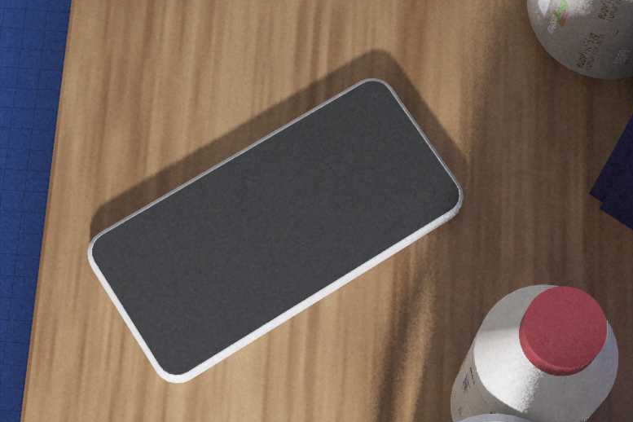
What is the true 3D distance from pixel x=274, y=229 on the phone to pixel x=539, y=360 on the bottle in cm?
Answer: 17.8 cm.
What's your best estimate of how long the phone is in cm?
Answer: 15.6 cm.
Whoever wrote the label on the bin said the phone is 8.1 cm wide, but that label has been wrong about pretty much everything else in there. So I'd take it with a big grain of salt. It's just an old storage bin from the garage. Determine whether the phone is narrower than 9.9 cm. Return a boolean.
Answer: True
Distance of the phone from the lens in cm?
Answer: 73.7 cm.
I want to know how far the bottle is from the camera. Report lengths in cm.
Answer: 59.8 cm.
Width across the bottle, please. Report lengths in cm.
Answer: 5.5 cm.
